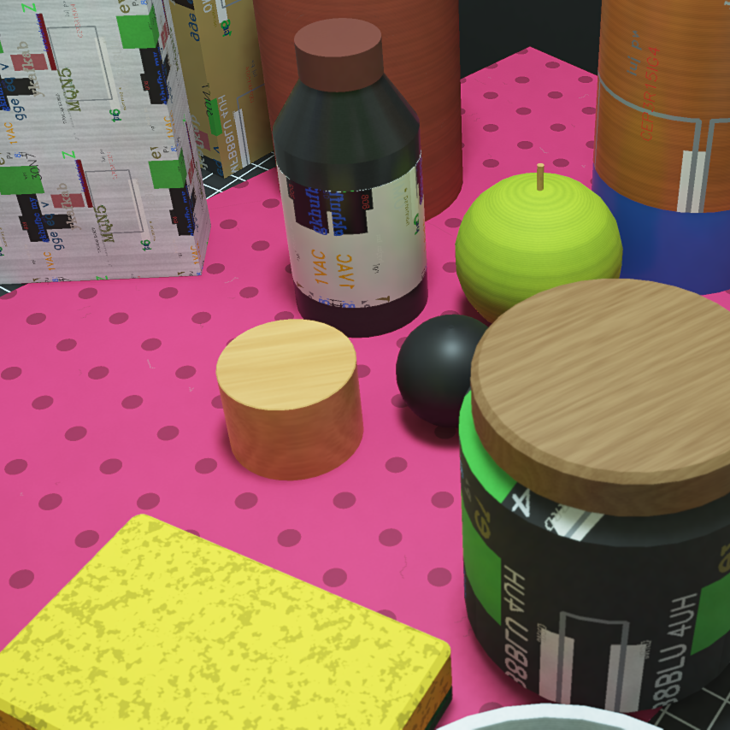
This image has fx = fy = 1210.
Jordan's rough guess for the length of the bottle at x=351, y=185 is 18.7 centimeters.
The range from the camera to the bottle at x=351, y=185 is 42.3 centimeters.
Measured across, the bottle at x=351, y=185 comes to 5.1 centimeters.
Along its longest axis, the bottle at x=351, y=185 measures 11.9 centimeters.
